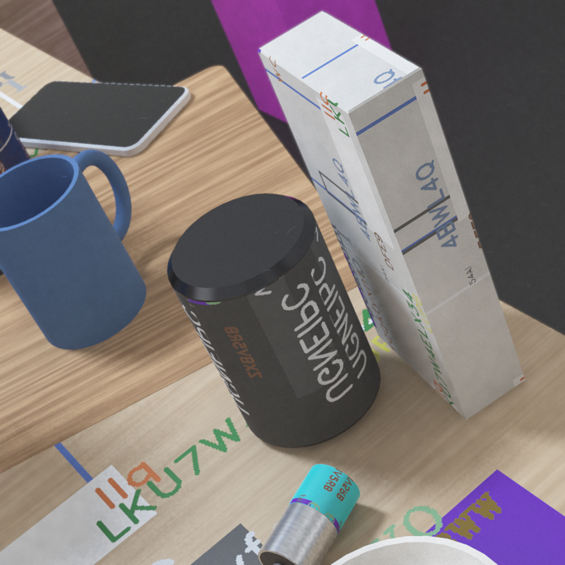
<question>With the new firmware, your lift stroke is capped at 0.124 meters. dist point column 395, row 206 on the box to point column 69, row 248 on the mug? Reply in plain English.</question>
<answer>Just about 0.252 meters.</answer>
